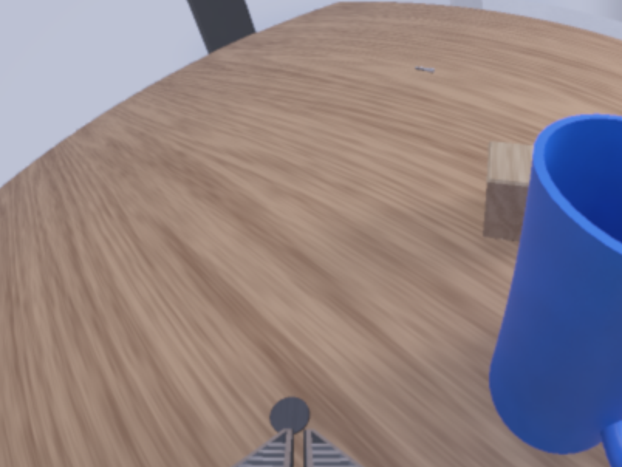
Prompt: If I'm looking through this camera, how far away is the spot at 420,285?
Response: 21 centimetres

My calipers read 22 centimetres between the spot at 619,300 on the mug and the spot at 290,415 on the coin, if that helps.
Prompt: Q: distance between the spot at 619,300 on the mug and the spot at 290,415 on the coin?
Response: 22 centimetres

